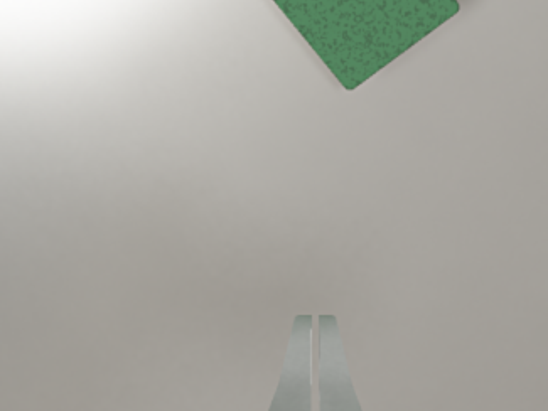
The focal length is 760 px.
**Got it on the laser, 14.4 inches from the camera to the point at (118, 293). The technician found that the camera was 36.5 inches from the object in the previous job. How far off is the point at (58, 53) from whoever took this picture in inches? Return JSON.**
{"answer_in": 12.2}

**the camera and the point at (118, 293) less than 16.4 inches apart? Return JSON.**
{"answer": true}

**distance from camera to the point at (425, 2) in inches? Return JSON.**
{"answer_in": 10.5}

